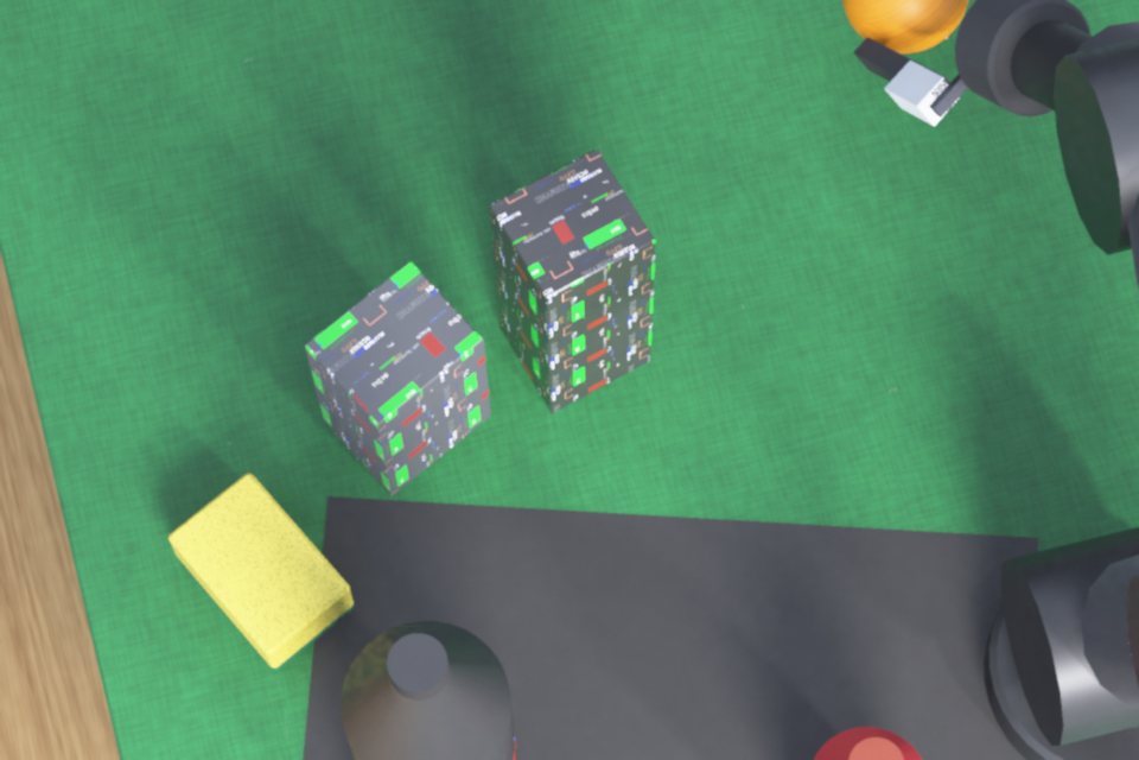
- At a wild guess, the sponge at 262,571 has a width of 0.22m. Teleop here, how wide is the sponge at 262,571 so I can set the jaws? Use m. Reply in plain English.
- Edge to edge, the sponge at 262,571 spans 0.06m.
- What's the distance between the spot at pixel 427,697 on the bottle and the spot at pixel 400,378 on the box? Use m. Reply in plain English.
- A string stretched from the spot at pixel 427,697 on the bottle to the spot at pixel 400,378 on the box would measure 0.29m.
